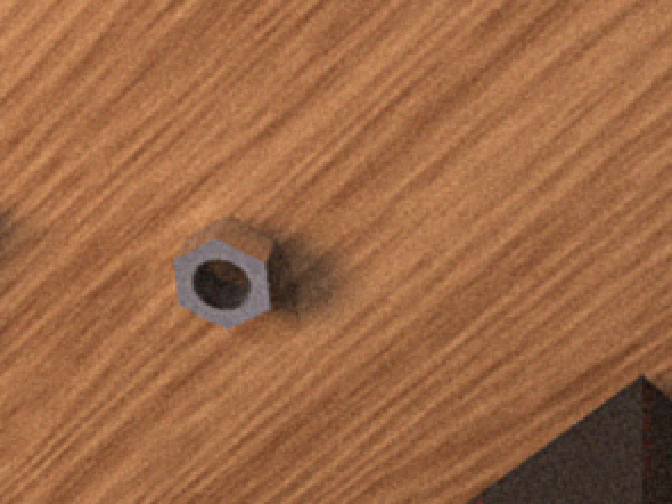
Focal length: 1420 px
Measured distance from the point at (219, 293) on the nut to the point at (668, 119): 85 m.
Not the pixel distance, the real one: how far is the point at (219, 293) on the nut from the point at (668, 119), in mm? About 85mm, going by the photo. Is 85 m a typo?
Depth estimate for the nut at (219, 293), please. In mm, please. 255mm
